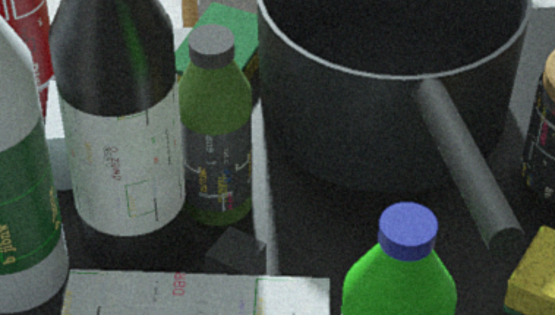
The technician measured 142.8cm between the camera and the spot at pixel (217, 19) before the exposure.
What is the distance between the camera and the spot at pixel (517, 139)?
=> 134.5cm
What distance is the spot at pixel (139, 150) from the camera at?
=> 109.9cm
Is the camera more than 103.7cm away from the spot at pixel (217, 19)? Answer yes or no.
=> yes
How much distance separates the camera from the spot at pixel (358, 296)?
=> 94.6cm
